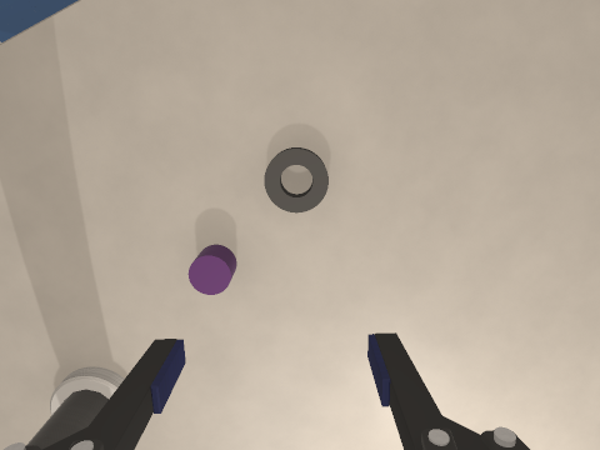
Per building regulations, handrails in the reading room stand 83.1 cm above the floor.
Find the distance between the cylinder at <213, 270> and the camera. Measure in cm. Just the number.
39.9
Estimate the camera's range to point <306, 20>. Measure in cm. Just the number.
37.1
